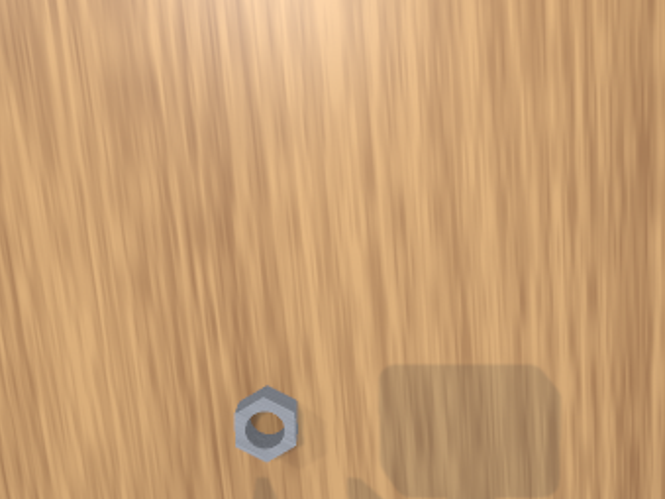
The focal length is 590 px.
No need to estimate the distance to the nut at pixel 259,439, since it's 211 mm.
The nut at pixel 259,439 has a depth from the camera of 211 mm.
